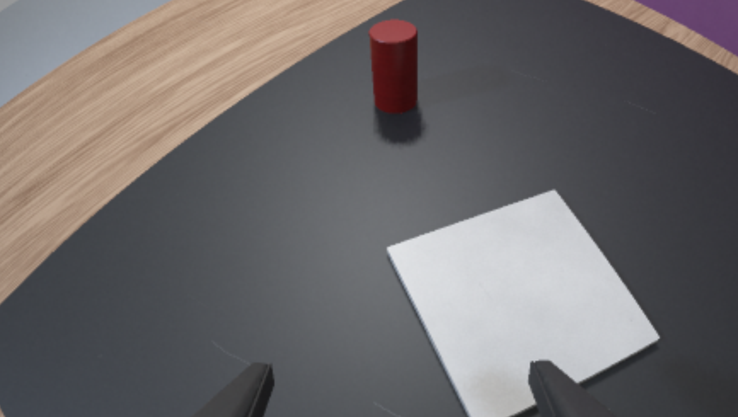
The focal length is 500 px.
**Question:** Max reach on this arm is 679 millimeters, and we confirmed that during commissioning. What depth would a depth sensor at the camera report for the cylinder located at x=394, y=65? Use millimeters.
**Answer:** 284

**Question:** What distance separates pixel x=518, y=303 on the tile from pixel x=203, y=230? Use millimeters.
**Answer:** 168

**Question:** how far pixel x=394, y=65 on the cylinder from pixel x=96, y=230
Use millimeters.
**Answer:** 202

